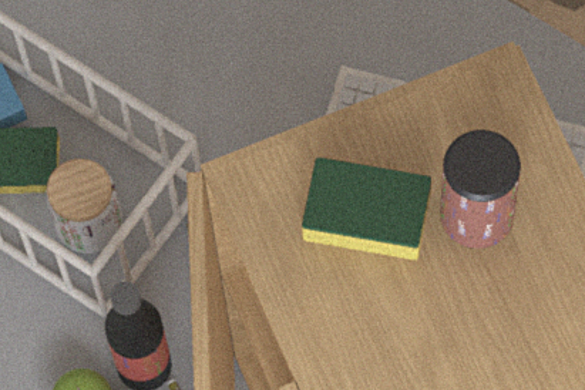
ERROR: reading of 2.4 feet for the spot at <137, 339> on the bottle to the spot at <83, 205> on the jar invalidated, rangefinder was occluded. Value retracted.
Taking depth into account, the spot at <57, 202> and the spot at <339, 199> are 1.9 feet apart.
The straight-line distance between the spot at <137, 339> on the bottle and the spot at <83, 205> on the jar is 0.6 feet.
